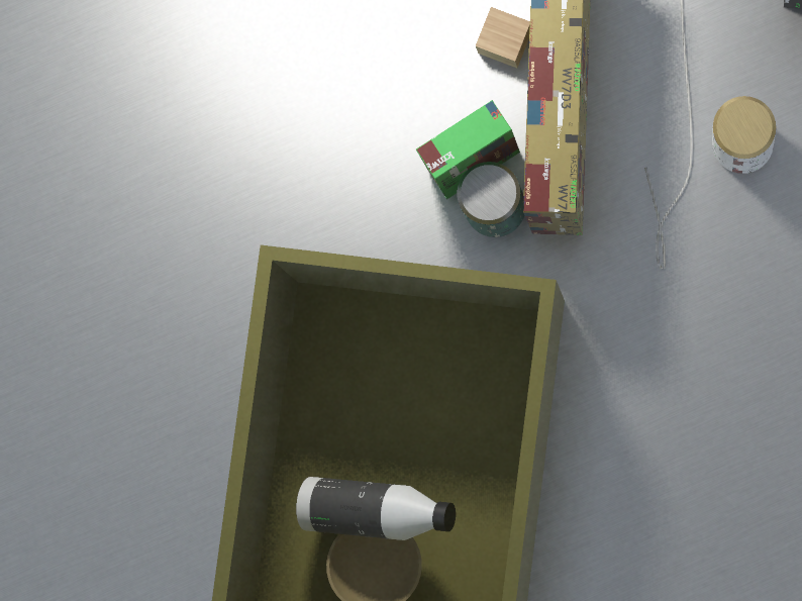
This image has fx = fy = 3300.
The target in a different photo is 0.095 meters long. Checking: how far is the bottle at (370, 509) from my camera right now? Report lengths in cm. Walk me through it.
True size ≈ 16.9 cm
Endpoints: (297, 502), (454, 517)
Size in the image = √((454 - 297)² + (517 - 502)²) = 158 px
Depth = focal length · true size / size in the image = 3300 · 16.9 / 158 = 353.0 cm
